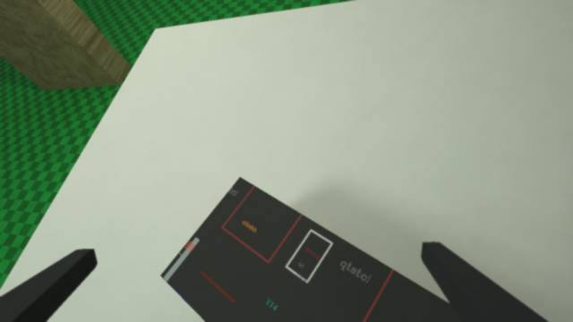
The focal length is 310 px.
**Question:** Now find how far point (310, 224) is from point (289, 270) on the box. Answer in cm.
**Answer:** 2.4 cm

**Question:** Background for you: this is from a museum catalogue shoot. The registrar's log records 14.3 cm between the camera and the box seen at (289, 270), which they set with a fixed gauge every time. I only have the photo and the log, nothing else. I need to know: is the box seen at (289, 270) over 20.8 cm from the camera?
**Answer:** no

